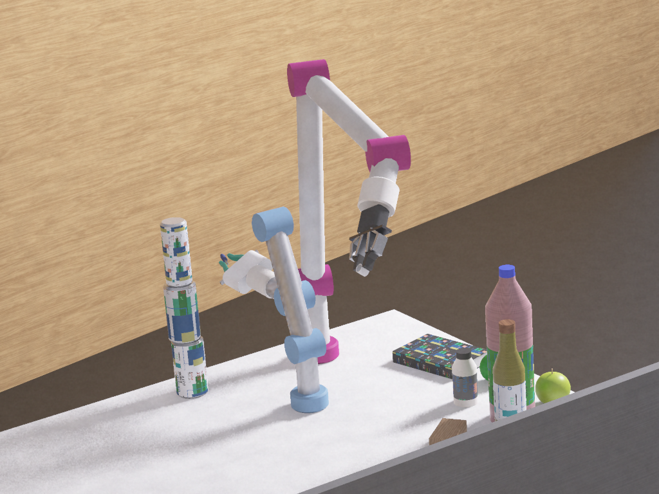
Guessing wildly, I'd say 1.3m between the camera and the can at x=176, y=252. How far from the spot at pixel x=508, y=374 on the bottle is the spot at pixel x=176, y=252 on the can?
0.72m

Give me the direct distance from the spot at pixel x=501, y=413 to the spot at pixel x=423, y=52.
4.06m

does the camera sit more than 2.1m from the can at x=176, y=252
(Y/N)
Y

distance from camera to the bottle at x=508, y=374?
3.19m

